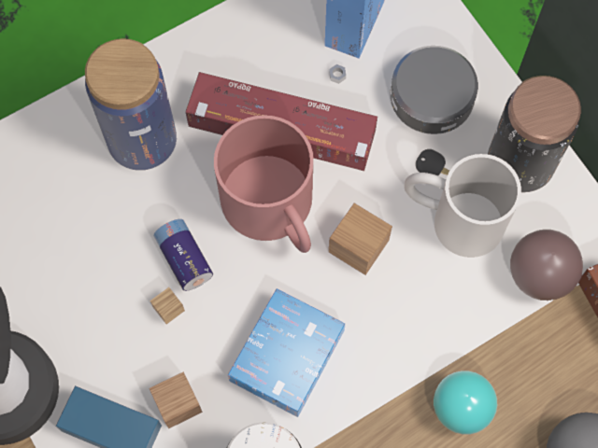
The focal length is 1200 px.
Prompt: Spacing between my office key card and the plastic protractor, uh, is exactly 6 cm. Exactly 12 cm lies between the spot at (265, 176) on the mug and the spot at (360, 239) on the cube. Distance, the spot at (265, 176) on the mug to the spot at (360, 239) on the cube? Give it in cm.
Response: 12

